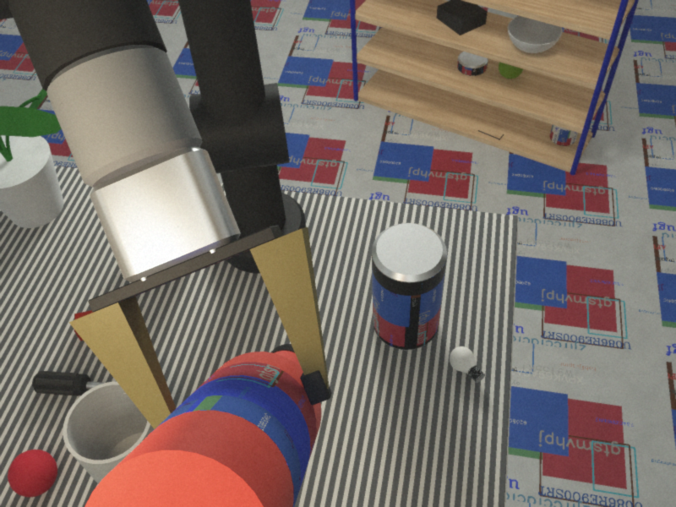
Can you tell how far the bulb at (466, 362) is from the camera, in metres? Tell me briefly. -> 0.652 m from the camera.
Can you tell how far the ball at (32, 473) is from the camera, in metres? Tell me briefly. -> It's 0.588 m away.
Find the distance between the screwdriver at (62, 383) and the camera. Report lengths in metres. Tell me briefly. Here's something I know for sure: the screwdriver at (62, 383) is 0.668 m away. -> 0.668 m.
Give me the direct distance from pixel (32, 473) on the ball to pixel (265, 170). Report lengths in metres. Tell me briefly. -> 0.341 m
